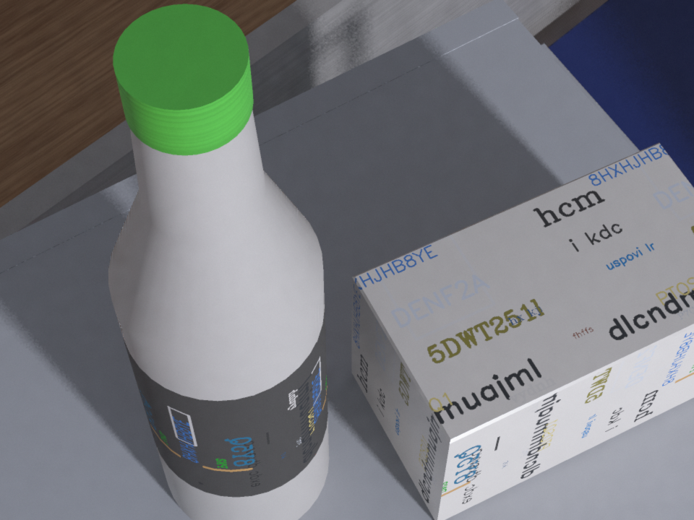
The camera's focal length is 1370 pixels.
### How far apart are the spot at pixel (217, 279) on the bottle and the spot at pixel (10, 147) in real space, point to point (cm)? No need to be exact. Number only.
185

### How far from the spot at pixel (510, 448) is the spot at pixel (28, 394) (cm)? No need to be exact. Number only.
18

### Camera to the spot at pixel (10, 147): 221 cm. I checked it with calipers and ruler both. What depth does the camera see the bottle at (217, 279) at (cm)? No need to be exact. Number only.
36

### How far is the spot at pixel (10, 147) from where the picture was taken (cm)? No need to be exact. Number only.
221

